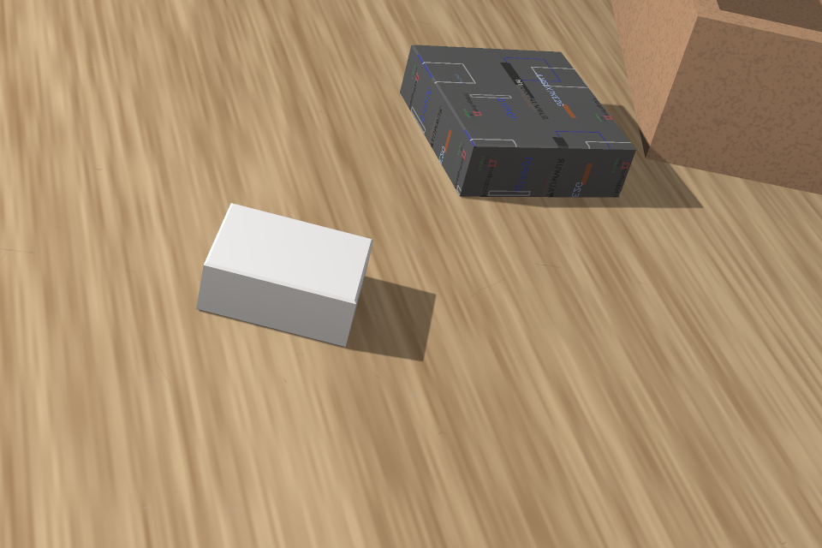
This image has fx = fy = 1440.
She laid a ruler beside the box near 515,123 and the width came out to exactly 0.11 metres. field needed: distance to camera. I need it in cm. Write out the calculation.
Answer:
Real size = 11.0 cm (as stated)
Edge pixels: (416, 119), (620, 129)
Size in the image = √((620 - 416)² + (129 - 119)²) = 204 px
Depth = focal length × real size / size in the image = 1440 × 11.0 / 204 = 77.6 cm
